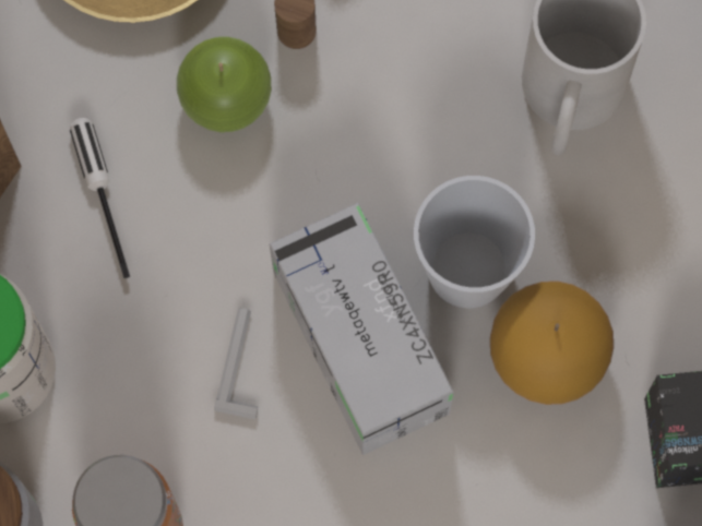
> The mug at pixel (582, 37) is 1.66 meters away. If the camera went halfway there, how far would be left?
0.83 meters
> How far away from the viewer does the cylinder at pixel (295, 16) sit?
1.61 meters
